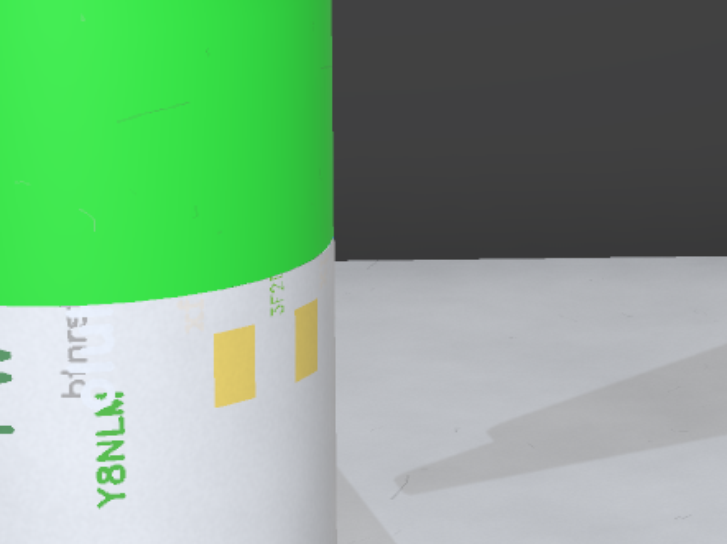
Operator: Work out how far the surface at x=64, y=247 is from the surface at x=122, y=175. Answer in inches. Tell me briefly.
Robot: Measured in 3D, the distance from the surface at x=64, y=247 to the surface at x=122, y=175 is 0.5 in.
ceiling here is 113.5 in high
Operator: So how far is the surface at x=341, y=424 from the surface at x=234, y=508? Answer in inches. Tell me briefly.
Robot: Between the surface at x=341, y=424 and the surface at x=234, y=508, the distance is 17.2 in.
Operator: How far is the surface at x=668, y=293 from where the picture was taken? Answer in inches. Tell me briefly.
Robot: The depth of the surface at x=668, y=293 is 40.1 in.
